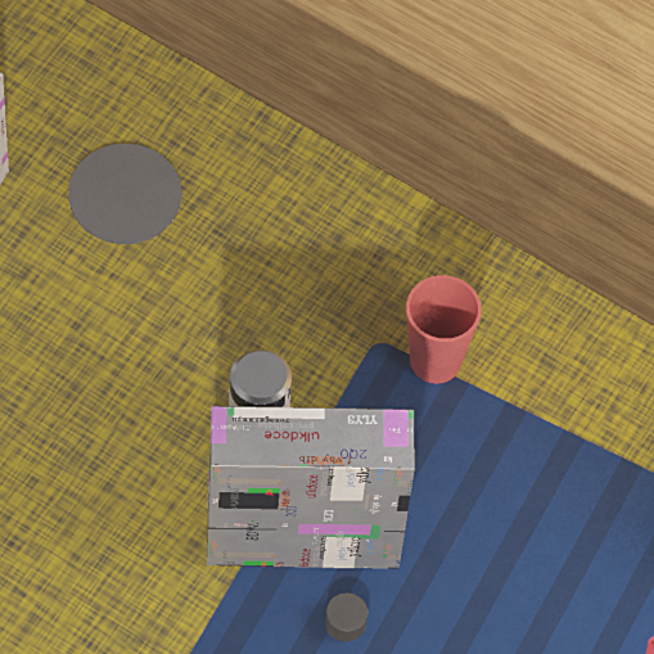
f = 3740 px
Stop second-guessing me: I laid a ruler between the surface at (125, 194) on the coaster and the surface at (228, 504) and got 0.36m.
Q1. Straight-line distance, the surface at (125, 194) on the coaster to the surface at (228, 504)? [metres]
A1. 0.36

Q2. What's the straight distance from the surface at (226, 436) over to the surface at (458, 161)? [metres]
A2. 0.69

